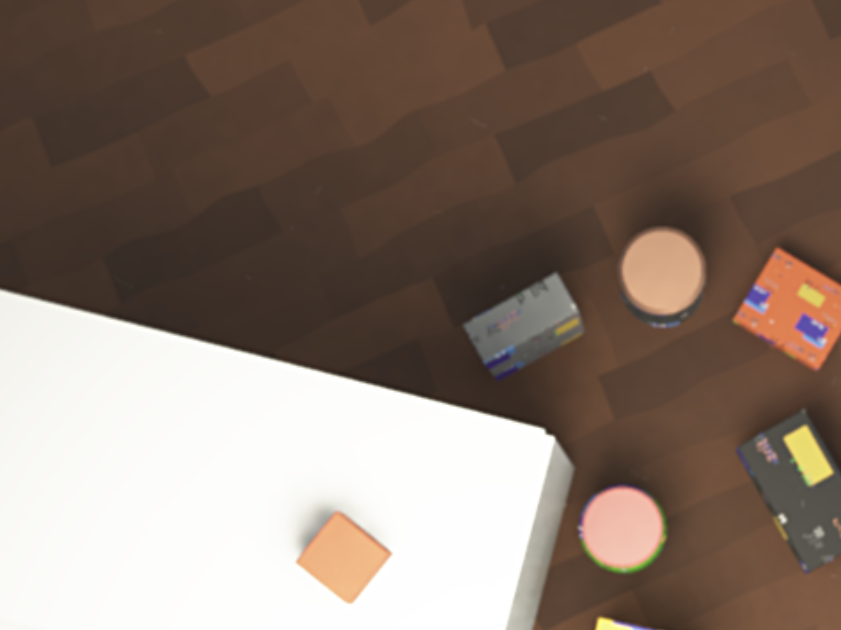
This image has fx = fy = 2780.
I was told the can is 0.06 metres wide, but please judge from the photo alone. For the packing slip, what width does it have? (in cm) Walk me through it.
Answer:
Depth ≈ 233.9 cm
Edge pixels: (620, 276), (705, 276)
Size in the image = 705 - 620 = 85 px
Real size = depth * size in the image / focal length = 233.9 * 85 / 2780 = 7.2 cm
